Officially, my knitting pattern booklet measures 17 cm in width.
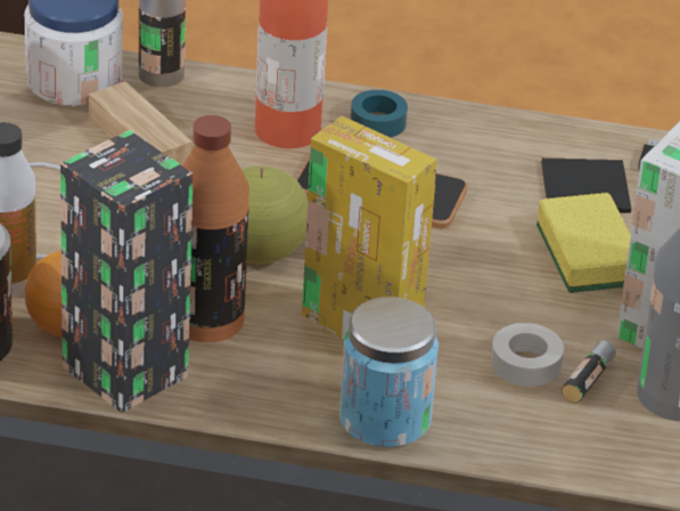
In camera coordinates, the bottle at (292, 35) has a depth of 241 cm.
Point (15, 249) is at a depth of 227 cm.
